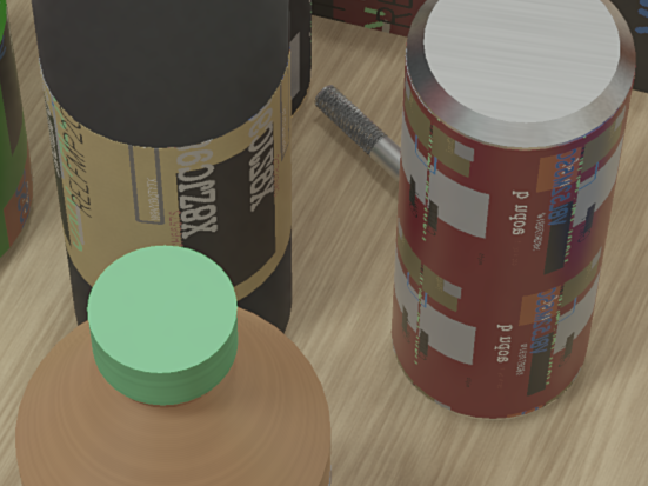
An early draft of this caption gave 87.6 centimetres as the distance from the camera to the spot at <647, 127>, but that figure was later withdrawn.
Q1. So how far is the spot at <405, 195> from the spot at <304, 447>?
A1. 10.3 centimetres or so.

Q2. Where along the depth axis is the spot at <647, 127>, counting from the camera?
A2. The spot at <647, 127> sits about 76.3 centimetres away.

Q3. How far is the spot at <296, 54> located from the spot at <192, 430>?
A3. About 21.4 centimetres apart.

